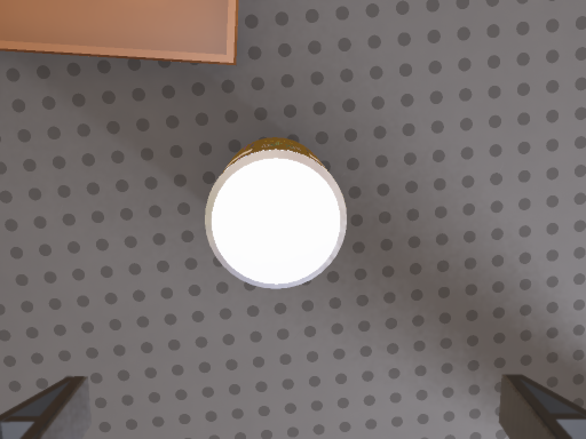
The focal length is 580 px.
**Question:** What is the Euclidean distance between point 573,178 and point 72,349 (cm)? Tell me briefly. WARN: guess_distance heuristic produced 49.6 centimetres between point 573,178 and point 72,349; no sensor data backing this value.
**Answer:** The distance from point 573,178 to point 72,349 is 38.1 cm.

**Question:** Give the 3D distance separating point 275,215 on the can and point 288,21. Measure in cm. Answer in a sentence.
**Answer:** The distance from point 275,215 on the can to point 288,21 is 15.5 cm.

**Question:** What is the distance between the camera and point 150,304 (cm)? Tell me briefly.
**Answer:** Along the camera's viewing axis, point 150,304 is 42 cm out.

